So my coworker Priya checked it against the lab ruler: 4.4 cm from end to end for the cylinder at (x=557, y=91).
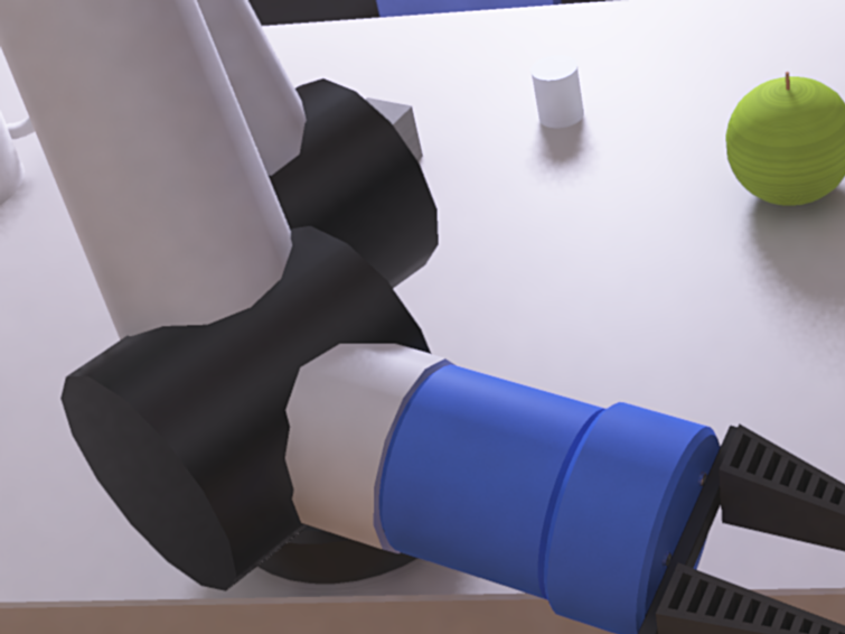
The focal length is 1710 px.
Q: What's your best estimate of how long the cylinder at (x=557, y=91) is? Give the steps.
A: Real size = 4.4 cm (from the question)
So the length is 4.4 cm.
